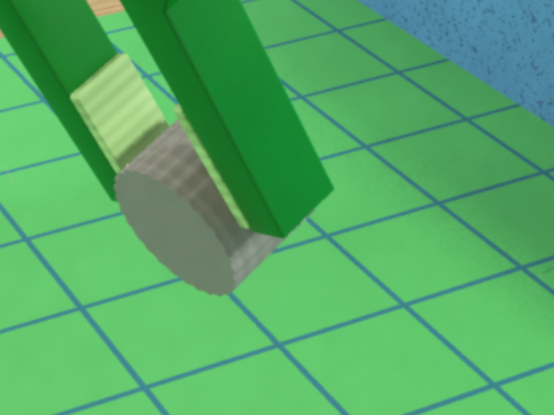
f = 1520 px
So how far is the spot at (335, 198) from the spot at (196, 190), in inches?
Straight-line distance, the spot at (335, 198) to the spot at (196, 190): 12.7 inches.
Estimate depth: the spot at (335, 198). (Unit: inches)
The spot at (335, 198) is at a depth of 21.2 inches.
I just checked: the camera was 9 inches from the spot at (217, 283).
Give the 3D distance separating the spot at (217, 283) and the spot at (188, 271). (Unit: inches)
Taking depth into account, the spot at (217, 283) and the spot at (188, 271) are 0.3 inches apart.
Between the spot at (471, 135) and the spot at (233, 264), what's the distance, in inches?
Going straight from the spot at (471, 135) to the spot at (233, 264) covers 14.6 inches.
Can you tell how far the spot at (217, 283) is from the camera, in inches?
The spot at (217, 283) has a depth from the camera of 9 inches.
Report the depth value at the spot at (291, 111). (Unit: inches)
In camera coordinates, the spot at (291, 111) has a depth of 8.2 inches.
